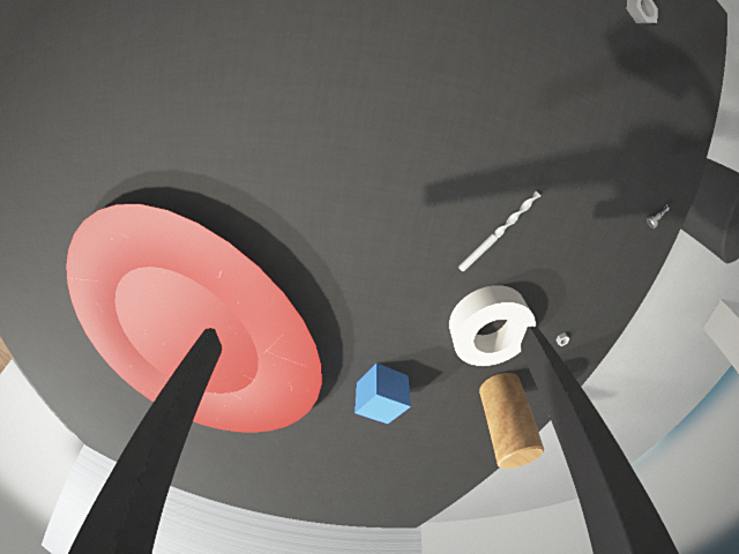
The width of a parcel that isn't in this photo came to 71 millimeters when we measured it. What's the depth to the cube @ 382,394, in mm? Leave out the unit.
212
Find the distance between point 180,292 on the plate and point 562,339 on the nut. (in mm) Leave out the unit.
306
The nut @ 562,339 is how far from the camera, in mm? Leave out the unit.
220
